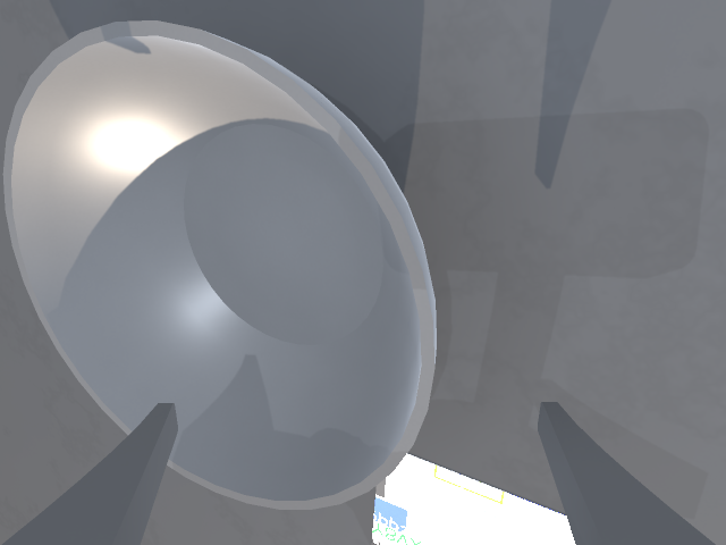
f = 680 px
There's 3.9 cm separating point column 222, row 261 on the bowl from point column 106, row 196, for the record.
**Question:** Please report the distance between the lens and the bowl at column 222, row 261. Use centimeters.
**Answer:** 21.2

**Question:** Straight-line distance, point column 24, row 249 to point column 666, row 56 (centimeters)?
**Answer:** 17.2

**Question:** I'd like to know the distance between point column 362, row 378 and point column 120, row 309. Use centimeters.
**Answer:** 8.1

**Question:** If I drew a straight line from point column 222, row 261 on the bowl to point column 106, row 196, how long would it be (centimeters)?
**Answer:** 3.9

